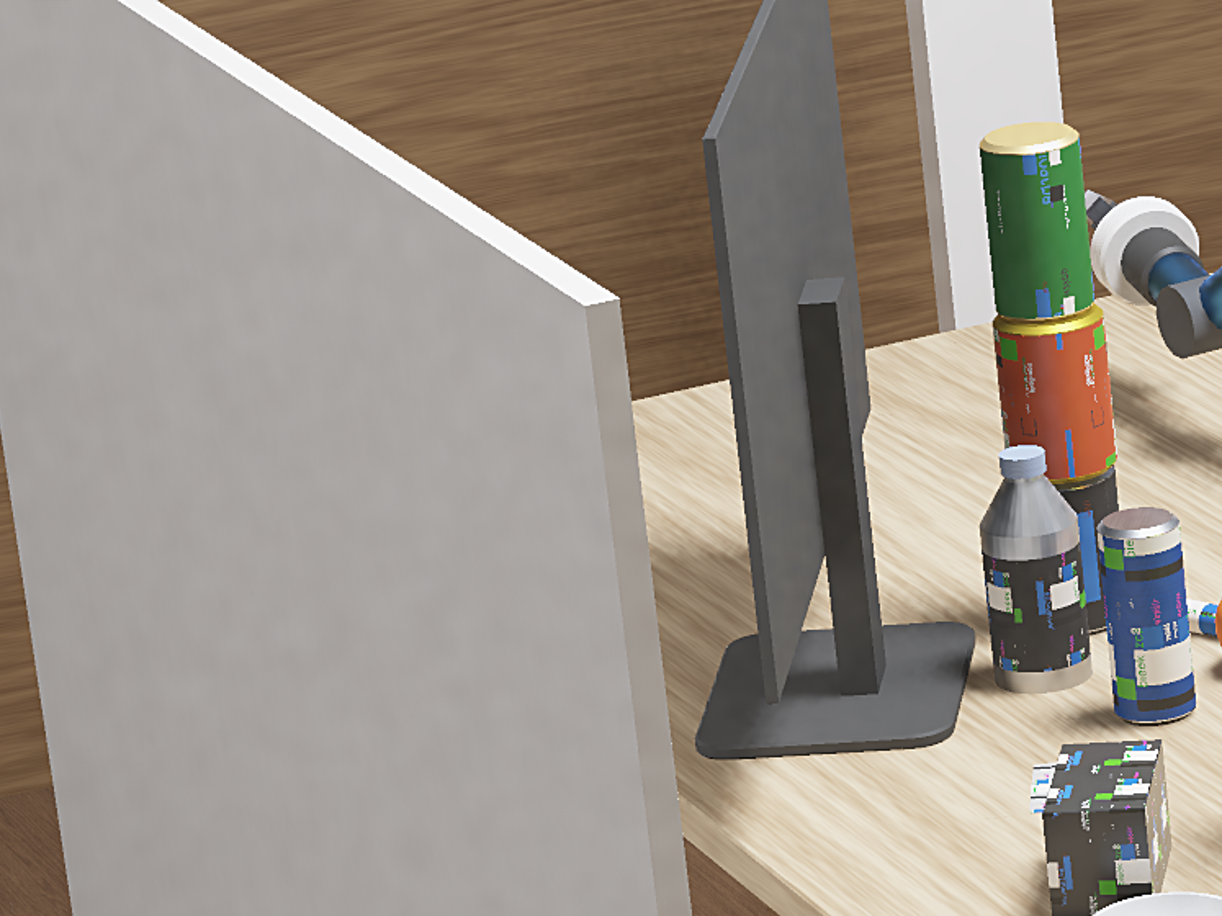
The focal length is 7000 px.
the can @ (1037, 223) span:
0.4 feet
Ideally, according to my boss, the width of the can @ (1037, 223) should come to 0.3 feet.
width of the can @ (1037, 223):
0.2 feet
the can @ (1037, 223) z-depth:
15.1 feet
